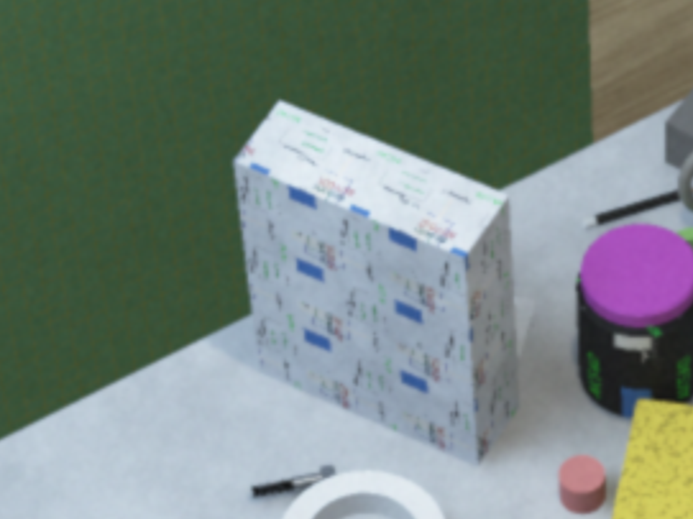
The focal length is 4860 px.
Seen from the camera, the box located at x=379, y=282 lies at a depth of 3.14 metres.
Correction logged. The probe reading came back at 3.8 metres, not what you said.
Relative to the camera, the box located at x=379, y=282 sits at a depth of 3.8 metres.
